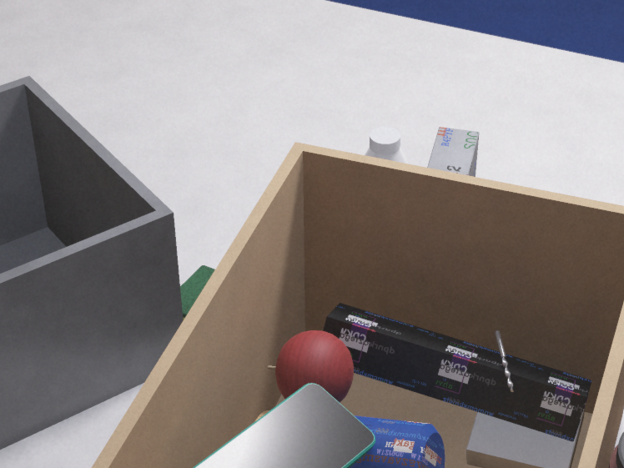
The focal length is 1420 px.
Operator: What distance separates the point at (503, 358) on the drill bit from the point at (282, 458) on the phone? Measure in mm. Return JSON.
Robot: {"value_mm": 231}
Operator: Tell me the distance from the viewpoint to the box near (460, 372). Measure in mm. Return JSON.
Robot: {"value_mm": 1138}
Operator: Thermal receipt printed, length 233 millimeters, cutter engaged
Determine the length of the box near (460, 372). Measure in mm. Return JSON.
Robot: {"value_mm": 217}
